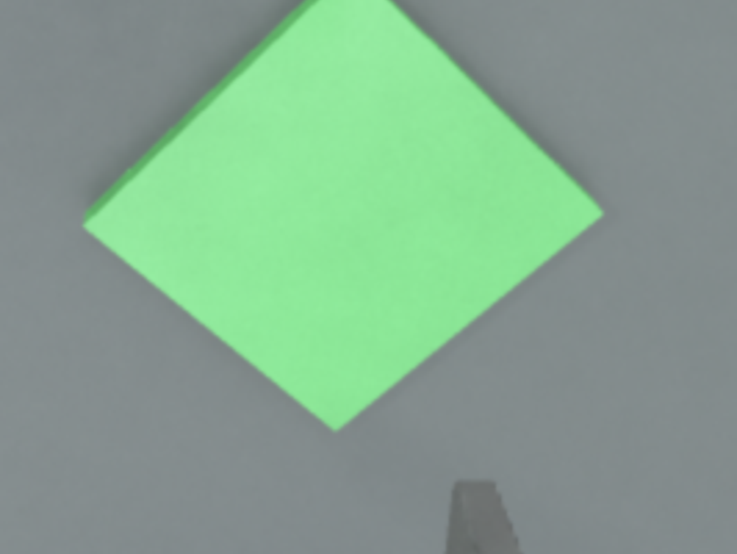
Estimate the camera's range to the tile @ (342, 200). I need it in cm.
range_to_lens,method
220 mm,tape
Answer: You said it's 22 centimetres.
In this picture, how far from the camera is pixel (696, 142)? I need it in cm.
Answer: Depth: 23.2 centimetres.
